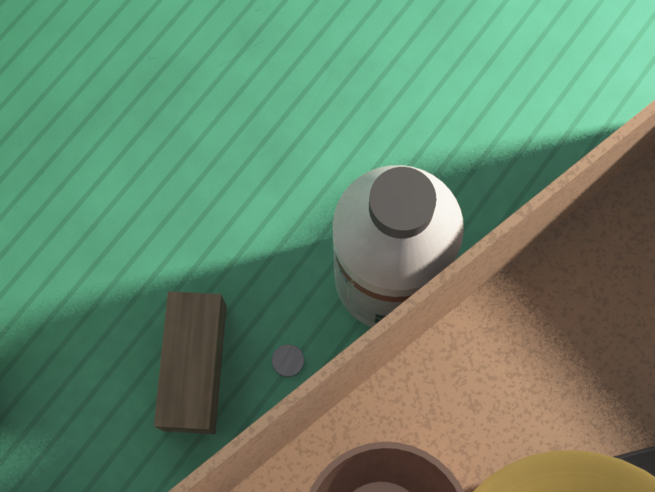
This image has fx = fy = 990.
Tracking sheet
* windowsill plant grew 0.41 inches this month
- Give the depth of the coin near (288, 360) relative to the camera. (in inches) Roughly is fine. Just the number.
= 22
